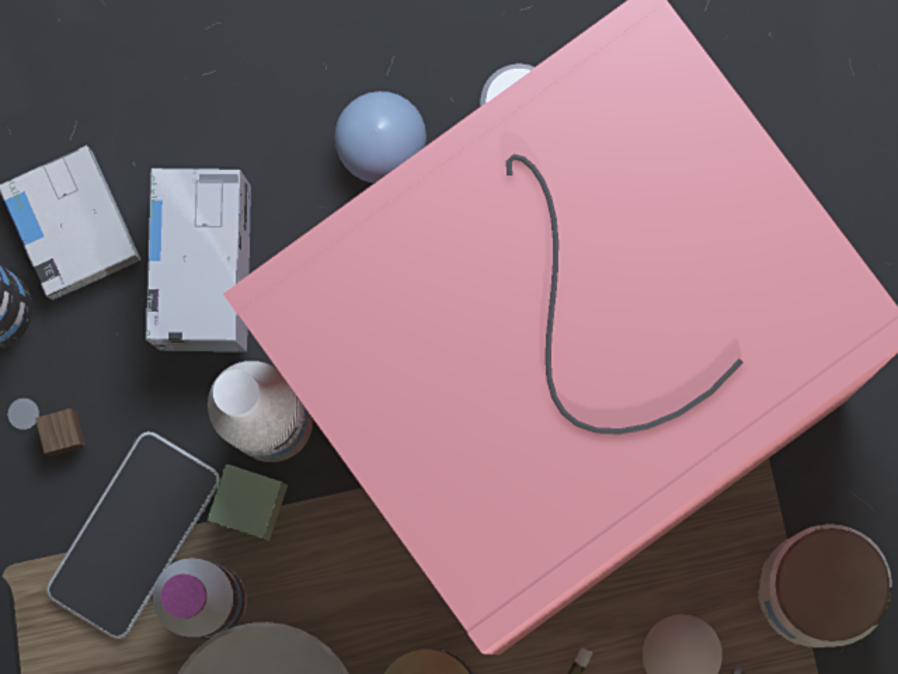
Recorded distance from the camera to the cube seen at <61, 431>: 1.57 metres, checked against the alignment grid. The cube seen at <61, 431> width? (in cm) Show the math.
Distance = 157.0 cm (from the question)
Endpoints: (41, 437), (80, 426)
Apparent span = √((80 − 41)² + (437 − 426)²) = 41 px
Focal length ≈ 2920 px
True span = distance × apparent span / focal length = 157.0 × 41 / 2920 = 2.2 cm
